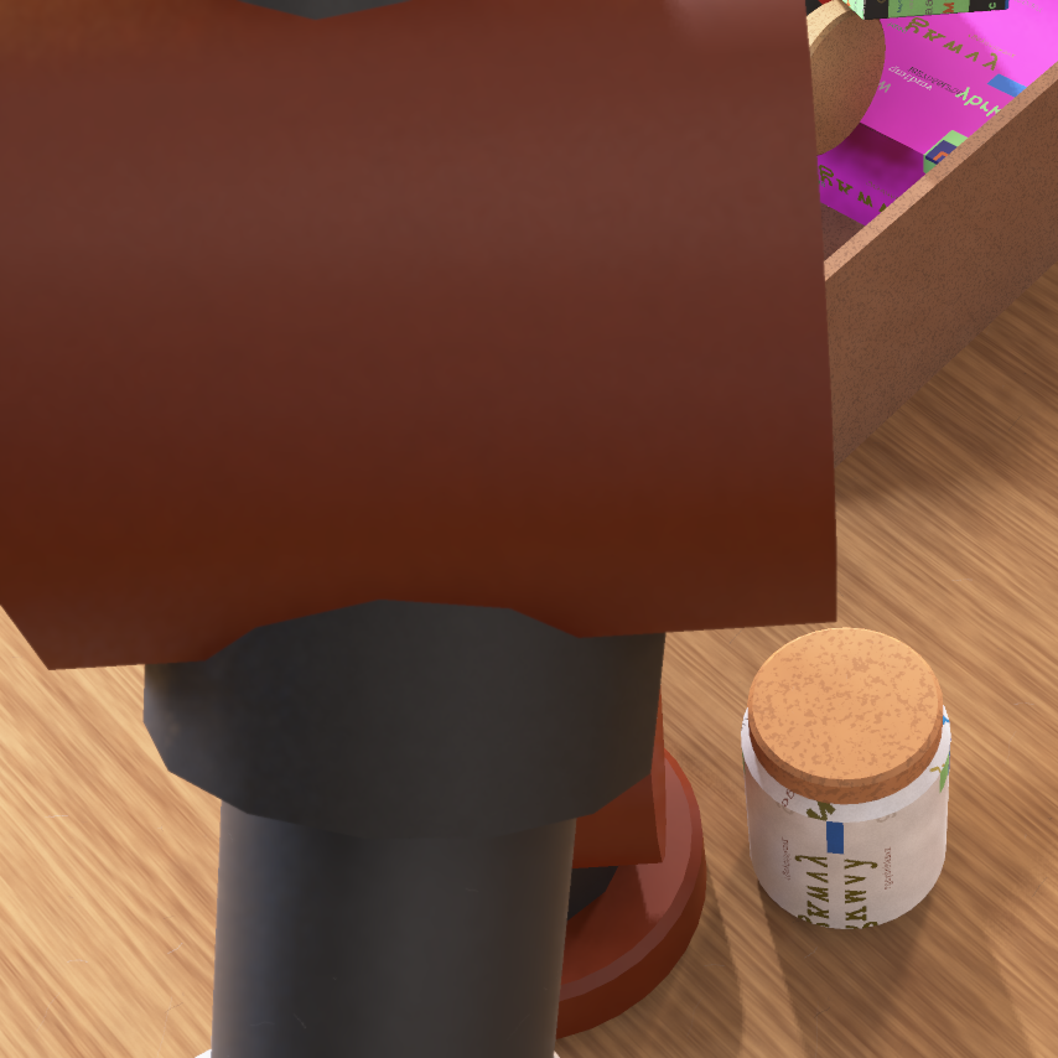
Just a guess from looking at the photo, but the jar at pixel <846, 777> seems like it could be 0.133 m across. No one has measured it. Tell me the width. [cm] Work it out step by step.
Distance from the camera ≈ 83.3 cm
Edge pixels: (745, 778), (948, 778)
Span in pixels = 948 − 745 = 203 px
Focal length ≈ 2280 px
Actual span = distance from the camera × span in pixels / focal length = 83.3 × 203 / 2280 = 7.4 cm
